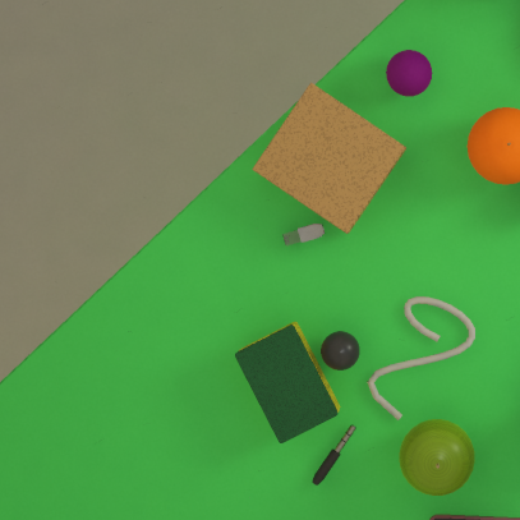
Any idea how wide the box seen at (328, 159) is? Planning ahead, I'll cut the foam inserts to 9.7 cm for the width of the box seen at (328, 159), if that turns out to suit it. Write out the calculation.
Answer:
Distance from the camera ~ 113.4 cm
Opposite edges: (281, 125), (377, 191)
Size in the image = sqrt((377 - 281)**2 + (191 - 125)**2) = 116 px
Focal length ~ 1240 px
True size = distance from the camera * size in the image / focal length = 113.4 * 116 / 1240 = 10.6 cm
